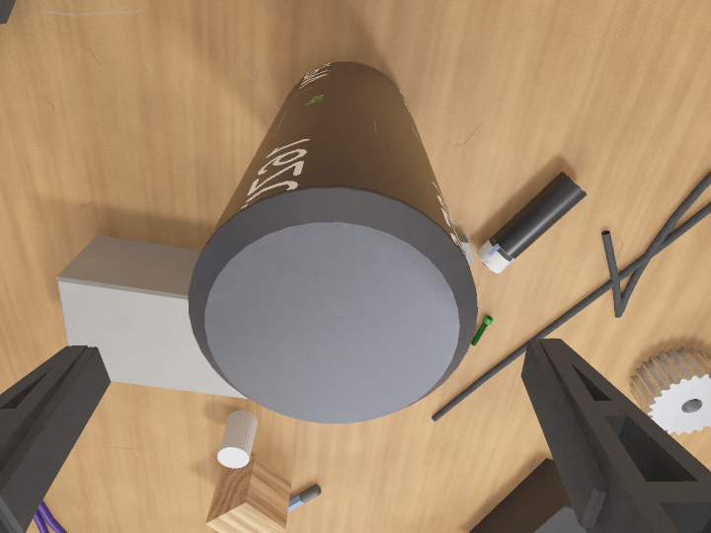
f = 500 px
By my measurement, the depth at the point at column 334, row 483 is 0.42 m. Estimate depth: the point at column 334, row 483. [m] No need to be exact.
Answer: 0.42
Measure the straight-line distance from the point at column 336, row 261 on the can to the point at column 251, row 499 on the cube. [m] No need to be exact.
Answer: 0.33
